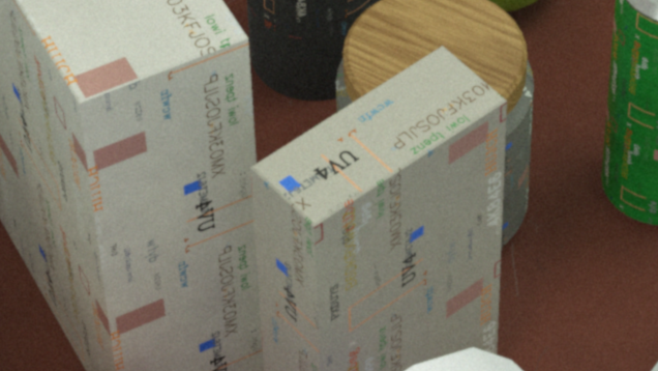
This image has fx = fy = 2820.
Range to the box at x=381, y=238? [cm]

Approximately 103 centimetres

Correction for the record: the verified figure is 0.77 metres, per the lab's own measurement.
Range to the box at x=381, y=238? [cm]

77 centimetres

